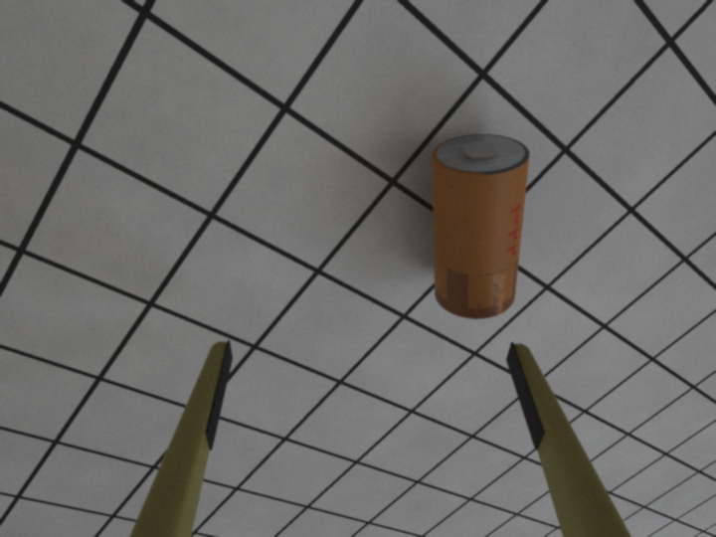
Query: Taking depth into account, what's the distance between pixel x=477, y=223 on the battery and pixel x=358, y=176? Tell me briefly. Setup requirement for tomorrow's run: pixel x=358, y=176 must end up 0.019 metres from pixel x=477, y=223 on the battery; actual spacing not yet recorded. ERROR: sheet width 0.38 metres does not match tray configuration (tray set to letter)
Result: Just about 0.038 metres.
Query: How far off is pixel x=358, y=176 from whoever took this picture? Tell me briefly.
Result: 0.154 metres from the camera.
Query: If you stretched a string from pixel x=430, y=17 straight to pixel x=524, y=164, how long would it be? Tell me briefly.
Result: Approximately 0.045 metres.
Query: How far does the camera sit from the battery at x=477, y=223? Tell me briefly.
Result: Close to 0.14 metres.
